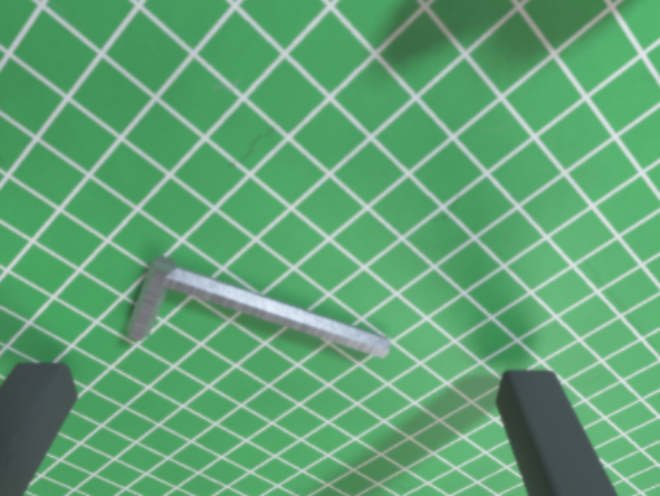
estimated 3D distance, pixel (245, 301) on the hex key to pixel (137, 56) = 2.2 inches
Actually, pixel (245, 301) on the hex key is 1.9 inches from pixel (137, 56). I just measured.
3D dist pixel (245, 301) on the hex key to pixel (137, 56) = 1.9 inches
